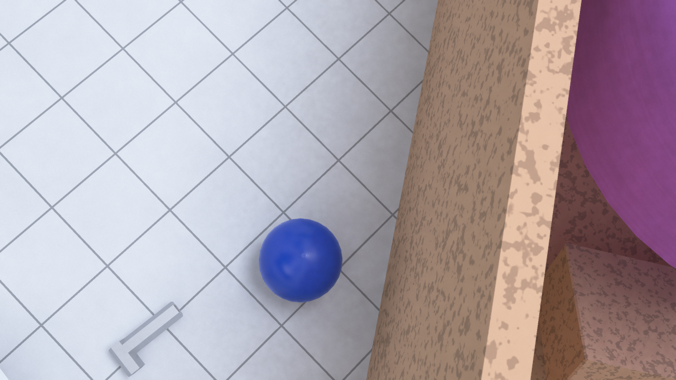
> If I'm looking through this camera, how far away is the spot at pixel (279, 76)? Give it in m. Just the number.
0.362
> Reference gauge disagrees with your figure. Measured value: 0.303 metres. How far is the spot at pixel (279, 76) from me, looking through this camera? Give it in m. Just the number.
0.303
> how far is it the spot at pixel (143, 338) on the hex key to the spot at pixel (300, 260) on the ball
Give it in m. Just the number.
0.072
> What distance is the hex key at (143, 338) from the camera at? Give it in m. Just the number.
0.266
